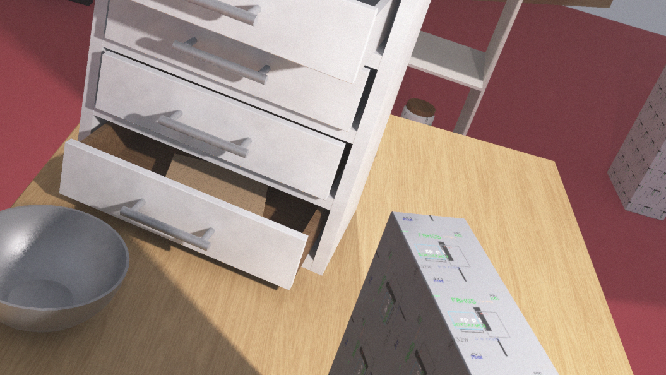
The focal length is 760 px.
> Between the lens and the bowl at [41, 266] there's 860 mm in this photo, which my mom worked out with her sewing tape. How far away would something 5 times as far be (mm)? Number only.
4300
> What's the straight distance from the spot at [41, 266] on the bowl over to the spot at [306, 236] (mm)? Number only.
303
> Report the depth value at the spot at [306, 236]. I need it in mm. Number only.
900
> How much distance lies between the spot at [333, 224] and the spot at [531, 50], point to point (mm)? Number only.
3602
